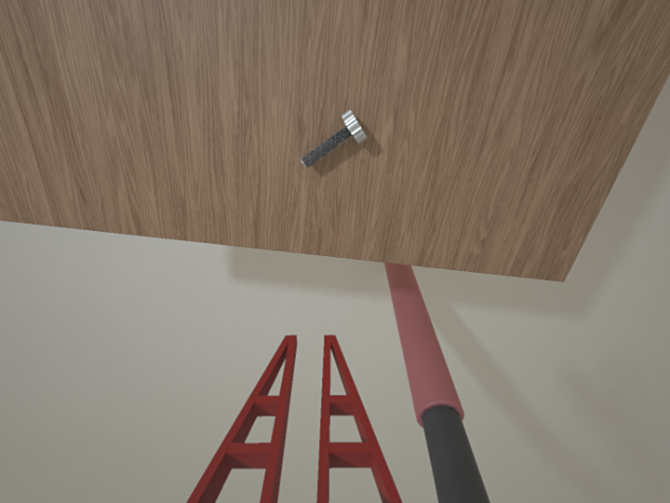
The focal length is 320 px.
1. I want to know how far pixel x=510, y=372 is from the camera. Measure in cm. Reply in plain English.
The z-distance from the camera to pixel x=510, y=372 is 144.7 centimeters.
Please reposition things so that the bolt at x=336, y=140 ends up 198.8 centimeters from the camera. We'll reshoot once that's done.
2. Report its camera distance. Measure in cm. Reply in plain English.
The distance from the camera to the bolt at x=336, y=140 is 37.6 centimeters.
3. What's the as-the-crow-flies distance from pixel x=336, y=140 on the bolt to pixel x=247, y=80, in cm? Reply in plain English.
A straight line from pixel x=336, y=140 on the bolt to pixel x=247, y=80 would be 12.6 centimeters long.
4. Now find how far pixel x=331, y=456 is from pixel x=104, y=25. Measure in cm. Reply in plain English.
Straight-line distance, pixel x=104, y=25 to pixel x=331, y=456: 48.6 centimeters.
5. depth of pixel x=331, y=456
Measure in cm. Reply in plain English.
Measured from the camera, pixel x=331, y=456 is 7.7 centimeters away.
